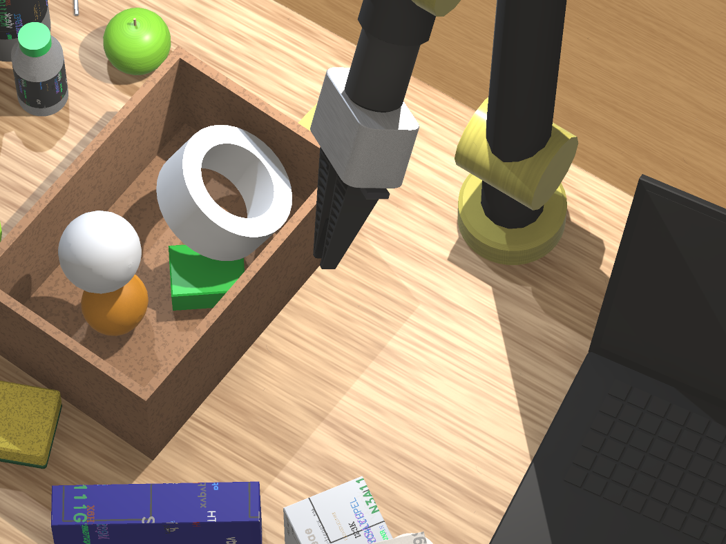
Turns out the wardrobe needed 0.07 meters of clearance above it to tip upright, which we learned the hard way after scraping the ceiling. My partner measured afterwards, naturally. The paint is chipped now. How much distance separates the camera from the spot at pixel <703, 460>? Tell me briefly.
Somewhere near 3.24 meters.
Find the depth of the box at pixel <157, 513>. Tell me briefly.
The camera is 3.13 meters from the box at pixel <157, 513>.
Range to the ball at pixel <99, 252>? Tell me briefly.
3.21 meters, roughly.
